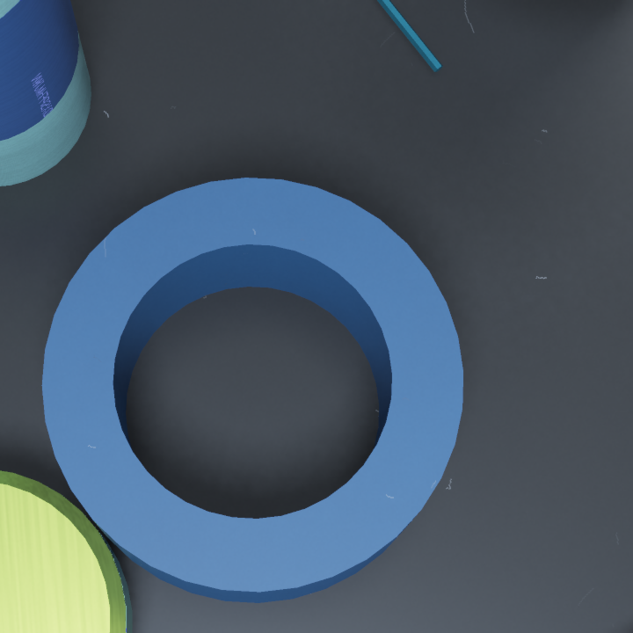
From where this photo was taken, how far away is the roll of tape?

It's 47.4cm away.

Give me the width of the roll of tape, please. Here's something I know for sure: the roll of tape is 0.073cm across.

It looks closer to 11.4cm, so I'd double-check that 0.073cm.

